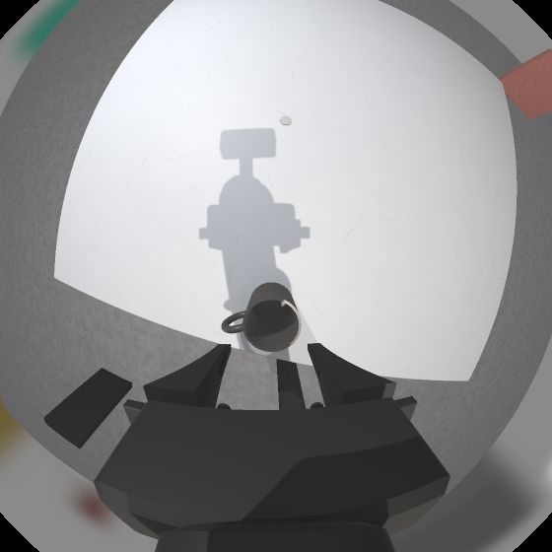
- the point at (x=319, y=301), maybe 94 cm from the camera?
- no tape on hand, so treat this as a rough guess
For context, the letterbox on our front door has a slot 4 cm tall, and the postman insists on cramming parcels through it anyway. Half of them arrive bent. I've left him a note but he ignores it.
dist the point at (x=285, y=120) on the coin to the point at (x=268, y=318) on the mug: 33 cm
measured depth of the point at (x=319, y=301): 36 cm
